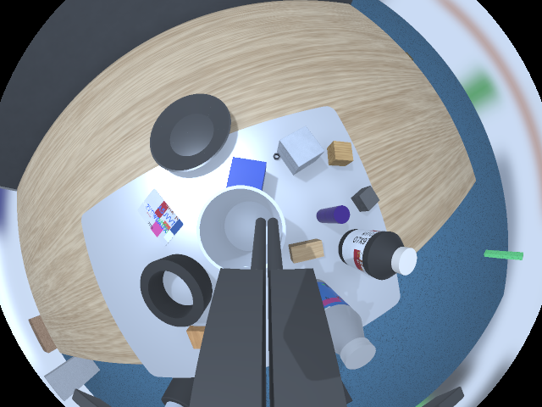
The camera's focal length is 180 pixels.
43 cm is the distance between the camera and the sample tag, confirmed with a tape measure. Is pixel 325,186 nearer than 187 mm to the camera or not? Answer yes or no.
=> No
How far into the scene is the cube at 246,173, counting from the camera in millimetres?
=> Roughly 228 mm
